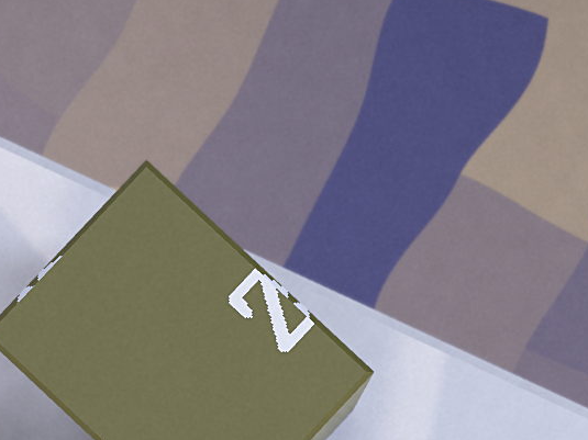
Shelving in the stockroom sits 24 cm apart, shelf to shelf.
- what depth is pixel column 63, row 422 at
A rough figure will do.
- About 68 cm from the camera.
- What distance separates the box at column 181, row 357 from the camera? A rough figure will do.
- Its depth is about 49 cm.
